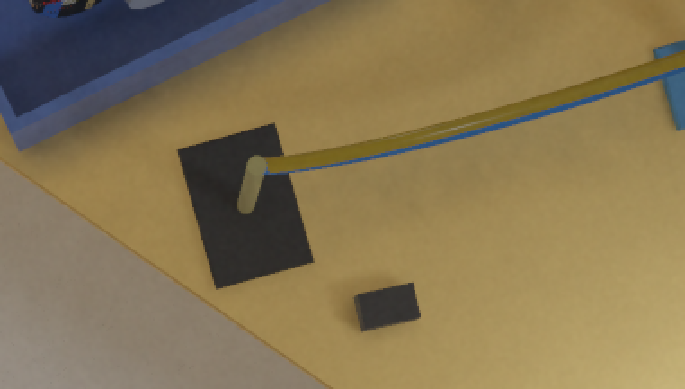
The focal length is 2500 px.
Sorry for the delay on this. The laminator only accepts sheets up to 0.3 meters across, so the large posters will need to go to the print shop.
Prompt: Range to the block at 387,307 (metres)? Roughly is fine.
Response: 2.2 meters

